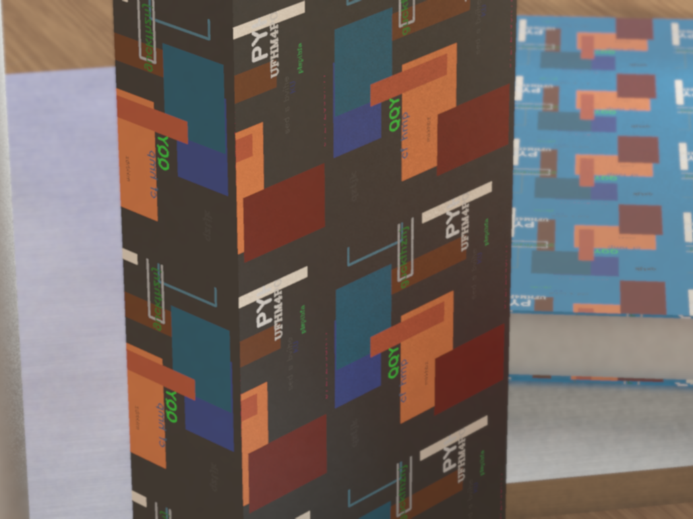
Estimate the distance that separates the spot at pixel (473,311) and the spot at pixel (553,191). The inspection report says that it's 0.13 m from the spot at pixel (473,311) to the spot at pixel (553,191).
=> 0.13 m
